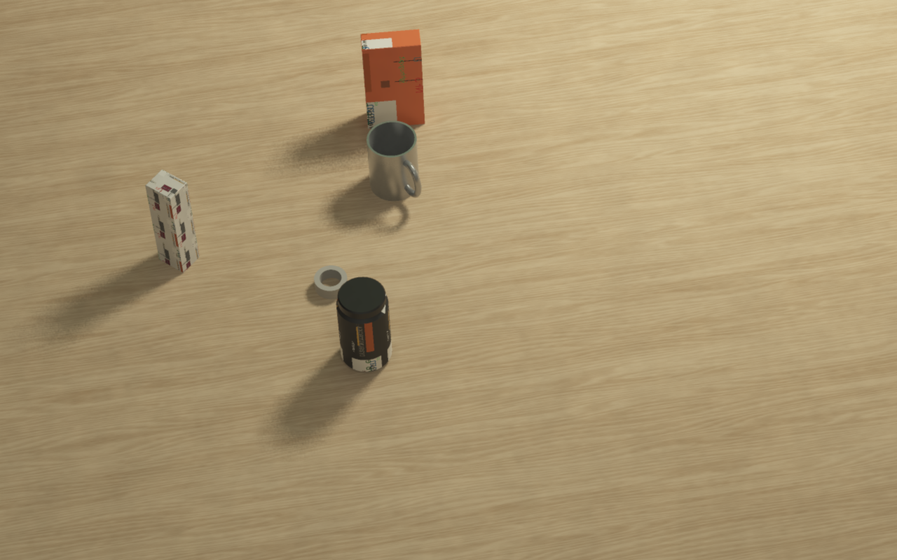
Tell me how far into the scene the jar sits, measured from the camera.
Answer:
10.6 feet
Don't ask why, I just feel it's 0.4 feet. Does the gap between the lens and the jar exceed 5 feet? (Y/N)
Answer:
Y
